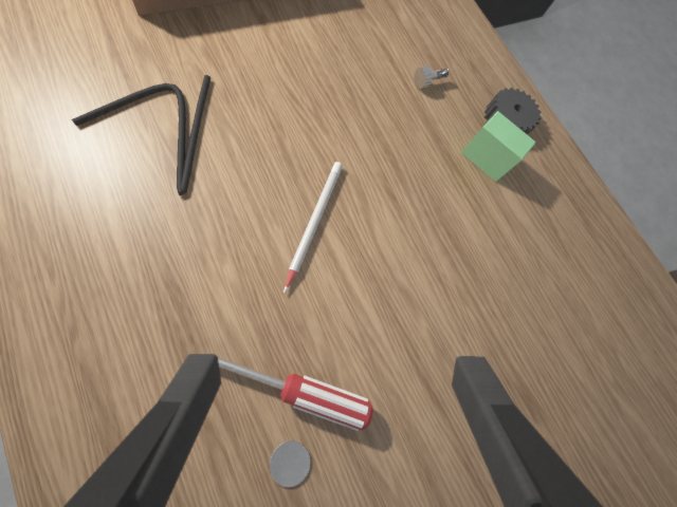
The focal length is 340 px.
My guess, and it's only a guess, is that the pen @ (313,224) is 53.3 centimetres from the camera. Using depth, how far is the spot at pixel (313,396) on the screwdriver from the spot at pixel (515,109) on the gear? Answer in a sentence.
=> The Euclidean distance from the spot at pixel (313,396) on the screwdriver to the spot at pixel (515,109) on the gear measures 31.9 centimetres.
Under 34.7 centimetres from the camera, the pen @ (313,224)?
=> Yes.
